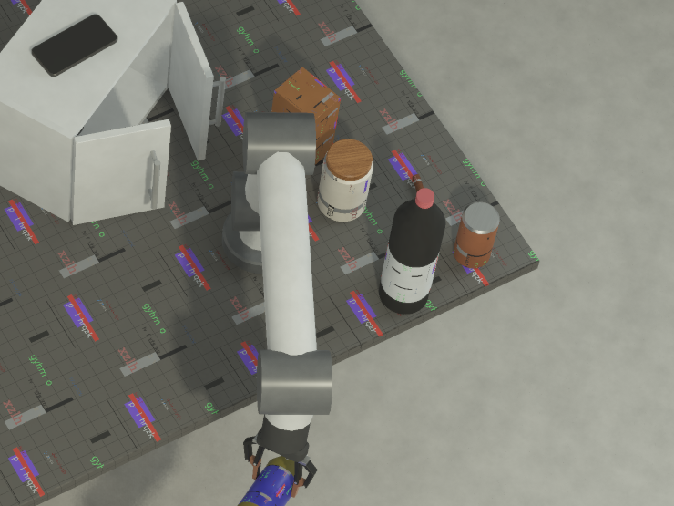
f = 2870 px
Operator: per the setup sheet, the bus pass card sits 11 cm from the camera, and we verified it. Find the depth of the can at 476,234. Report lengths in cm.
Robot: 495 cm.
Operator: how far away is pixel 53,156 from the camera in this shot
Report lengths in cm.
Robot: 487 cm.
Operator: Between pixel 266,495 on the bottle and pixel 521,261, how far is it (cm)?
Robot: 72 cm.
